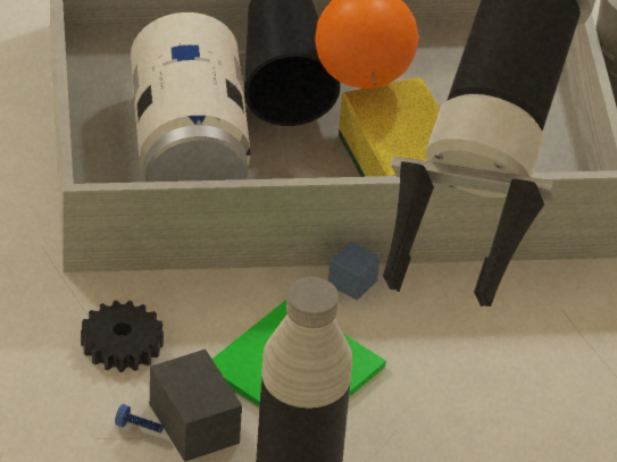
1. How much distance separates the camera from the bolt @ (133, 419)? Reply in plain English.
1.9 metres, roughly.
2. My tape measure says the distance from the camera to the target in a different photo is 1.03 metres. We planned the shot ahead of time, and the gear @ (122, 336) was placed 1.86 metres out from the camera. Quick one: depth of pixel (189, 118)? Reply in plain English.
1.92 metres from the camera.
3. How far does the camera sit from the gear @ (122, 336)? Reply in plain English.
The camera is 1.86 metres from the gear @ (122, 336).
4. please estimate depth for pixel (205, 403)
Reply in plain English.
Depth: 1.79 metres.
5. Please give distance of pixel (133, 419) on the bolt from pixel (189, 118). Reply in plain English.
It comes to 0.22 metres.
